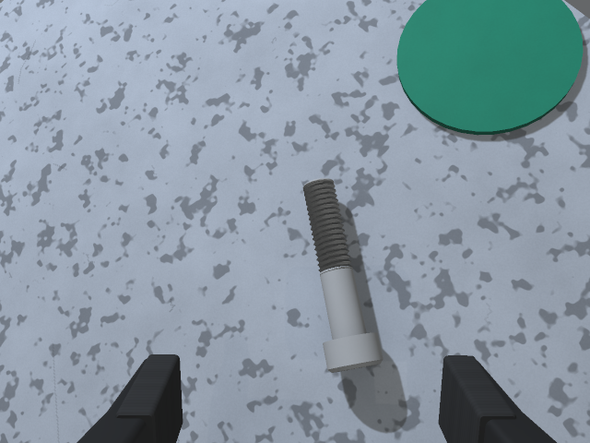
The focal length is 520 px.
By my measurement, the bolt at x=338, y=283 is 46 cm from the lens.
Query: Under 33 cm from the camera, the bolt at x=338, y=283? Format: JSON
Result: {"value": false}
